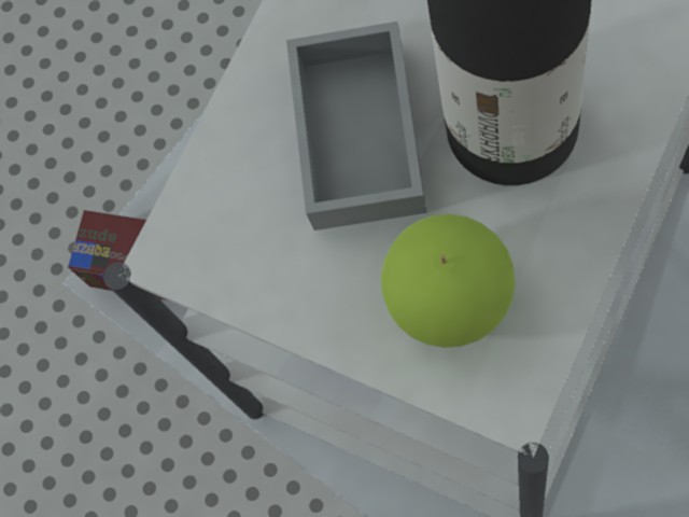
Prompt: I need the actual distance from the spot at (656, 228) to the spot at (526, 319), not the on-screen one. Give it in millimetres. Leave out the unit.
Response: 517

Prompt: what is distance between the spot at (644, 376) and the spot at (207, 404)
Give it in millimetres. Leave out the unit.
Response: 1054

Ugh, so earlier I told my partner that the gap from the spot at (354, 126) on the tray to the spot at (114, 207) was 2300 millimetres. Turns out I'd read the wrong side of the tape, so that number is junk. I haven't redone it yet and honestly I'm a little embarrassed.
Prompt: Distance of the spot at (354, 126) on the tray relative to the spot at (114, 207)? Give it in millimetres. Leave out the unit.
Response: 1485

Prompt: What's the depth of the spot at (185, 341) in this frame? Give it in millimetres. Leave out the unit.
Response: 990

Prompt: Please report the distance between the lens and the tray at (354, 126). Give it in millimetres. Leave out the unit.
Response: 854

